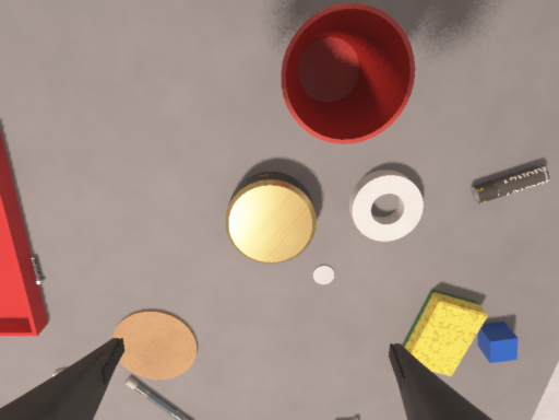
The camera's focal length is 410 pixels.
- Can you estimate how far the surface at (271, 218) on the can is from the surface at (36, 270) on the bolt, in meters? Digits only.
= 0.258
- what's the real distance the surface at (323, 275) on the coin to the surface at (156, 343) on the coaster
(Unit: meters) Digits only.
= 0.206
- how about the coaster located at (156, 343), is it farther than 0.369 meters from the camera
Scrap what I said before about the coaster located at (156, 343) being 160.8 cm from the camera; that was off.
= yes
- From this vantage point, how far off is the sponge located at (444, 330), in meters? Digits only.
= 0.429
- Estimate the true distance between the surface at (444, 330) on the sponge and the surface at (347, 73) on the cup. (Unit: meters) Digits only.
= 0.281
